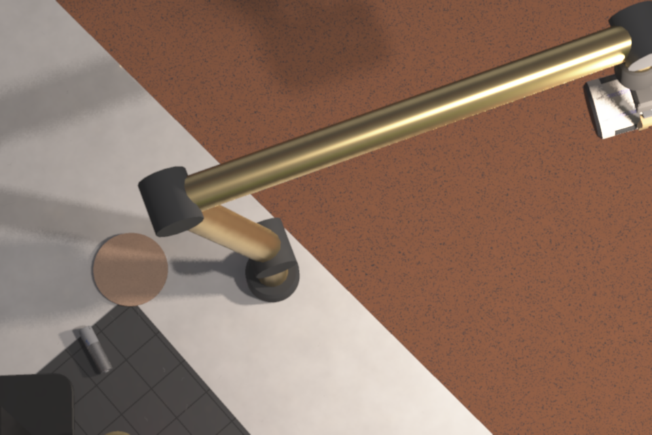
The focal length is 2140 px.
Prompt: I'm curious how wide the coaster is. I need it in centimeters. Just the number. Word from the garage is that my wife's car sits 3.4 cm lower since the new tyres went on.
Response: 10

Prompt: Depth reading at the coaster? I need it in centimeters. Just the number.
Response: 288

